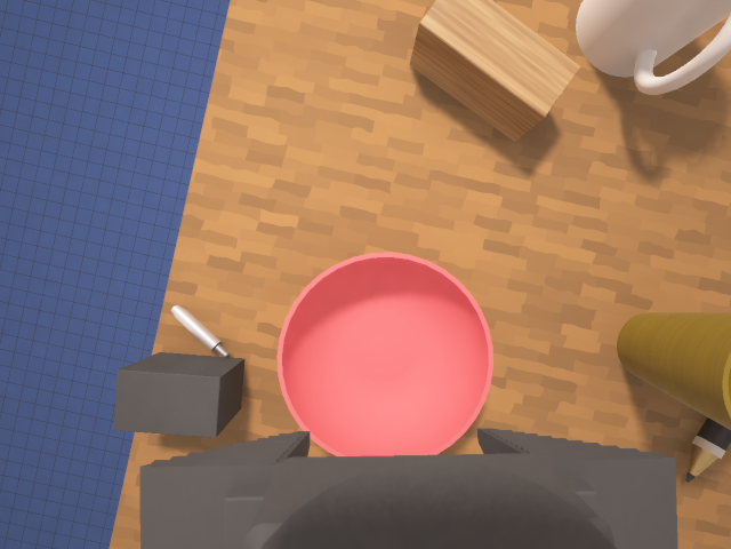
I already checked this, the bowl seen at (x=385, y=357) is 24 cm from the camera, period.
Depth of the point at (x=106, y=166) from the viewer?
114.2 cm
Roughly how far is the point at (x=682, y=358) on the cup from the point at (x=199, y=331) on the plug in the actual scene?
30.3 cm
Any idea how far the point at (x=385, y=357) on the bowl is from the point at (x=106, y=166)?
135.5 cm
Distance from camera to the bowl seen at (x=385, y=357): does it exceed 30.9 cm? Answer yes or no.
no
